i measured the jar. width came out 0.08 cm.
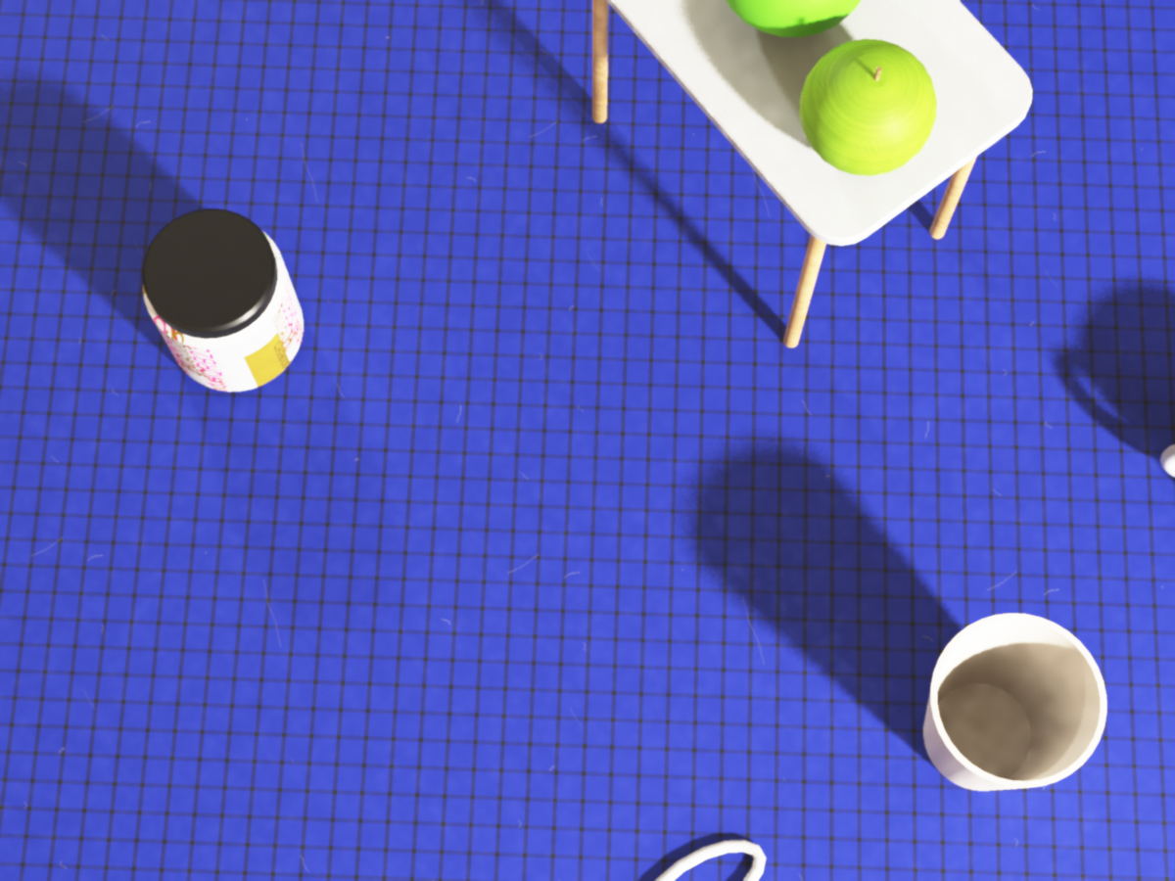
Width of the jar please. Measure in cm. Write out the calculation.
0.08 cm can't be right, so I'll go by the picture.
Depth ≈ 118.0 cm
Endpoints: (156, 324), (288, 275)
Size in the image = √((288 - 156)² + (324 - 275)²) = 141 px
Focal length ≈ 2070 px
True size = depth · size in the image / focal length = 118.0 · 141 / 2070 = 8.0 cm
